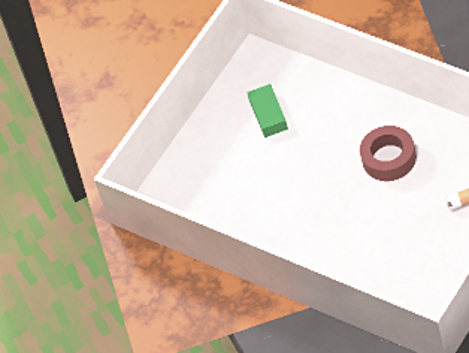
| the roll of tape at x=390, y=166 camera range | 275 centimeters |
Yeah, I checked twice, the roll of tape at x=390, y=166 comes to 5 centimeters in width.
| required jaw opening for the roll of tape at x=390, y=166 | 5 centimeters |
